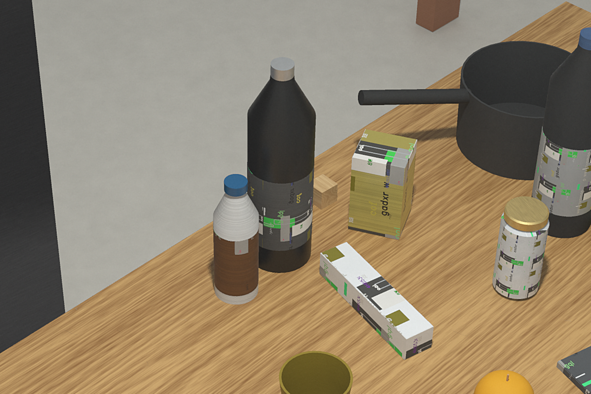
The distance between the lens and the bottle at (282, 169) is 1.9 m.
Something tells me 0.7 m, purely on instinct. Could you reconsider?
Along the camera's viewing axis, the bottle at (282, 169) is 1.9 m out.
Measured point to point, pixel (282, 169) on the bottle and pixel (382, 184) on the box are 0.2 m apart.
